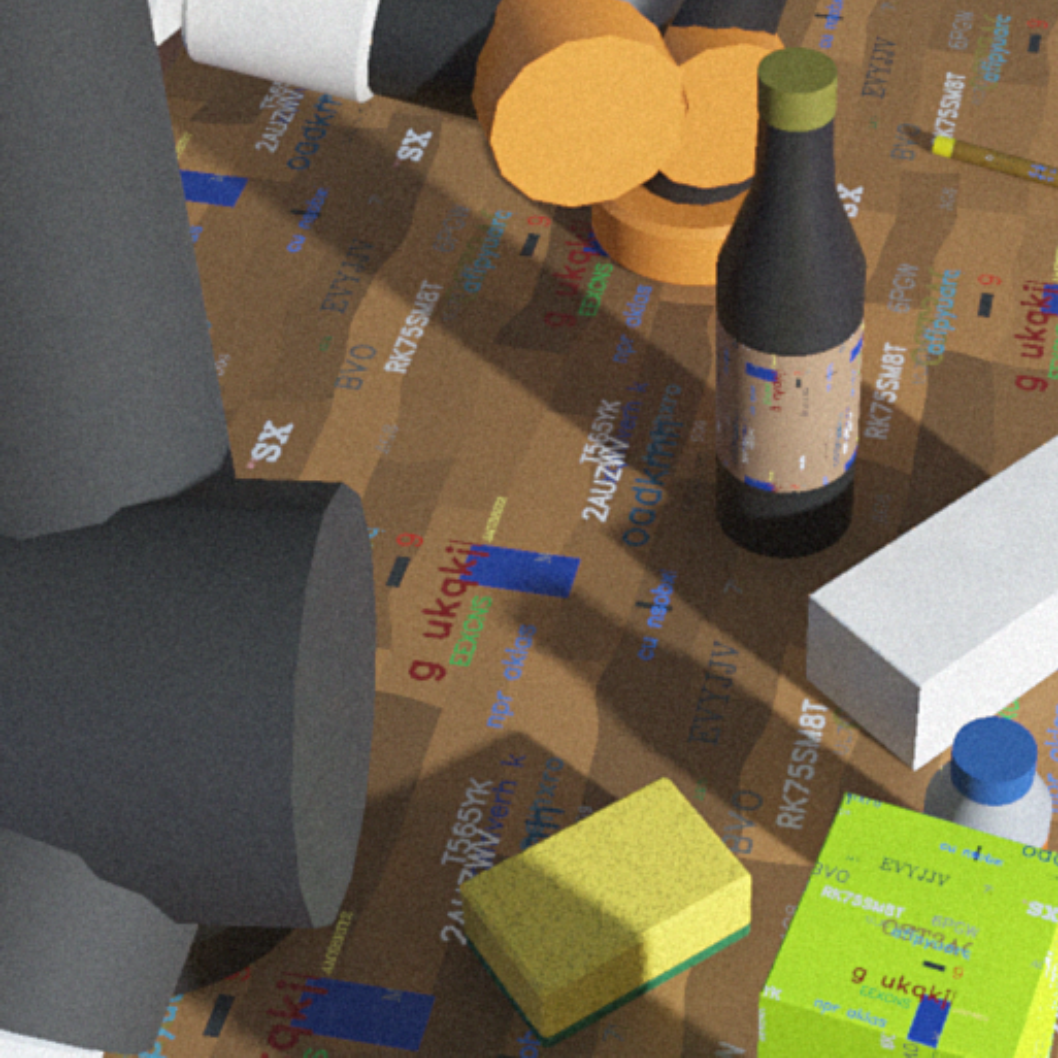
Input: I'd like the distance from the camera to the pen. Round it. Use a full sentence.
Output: The camera is separated from the pen by 126 centimetres.
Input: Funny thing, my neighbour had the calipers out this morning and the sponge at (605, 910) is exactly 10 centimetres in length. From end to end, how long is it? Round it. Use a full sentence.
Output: The longest visible dimension of the sponge at (605, 910) is 10 centimetres.
